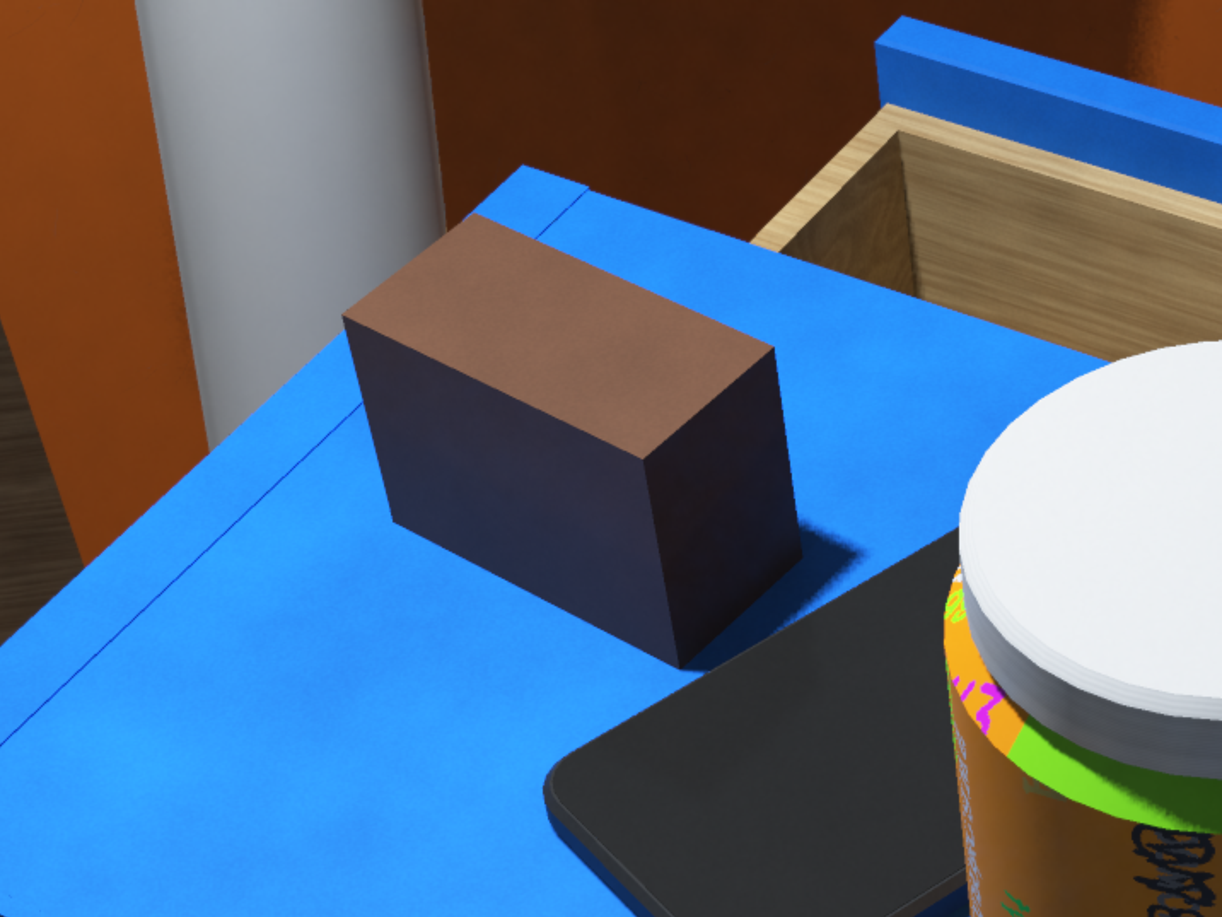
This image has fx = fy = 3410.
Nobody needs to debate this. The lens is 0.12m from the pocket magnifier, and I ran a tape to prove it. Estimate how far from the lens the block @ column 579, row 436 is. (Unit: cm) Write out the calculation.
Physical span ≈ 9.5 cm
Edges: (345, 311), (800, 546)
Apparent span = √((800 - 345)² + (546 - 311)²) = 512 px
Distance from the camera = focal length · physical span / apparent span = 3410 · 9.5 / 512 = 63.3 cm
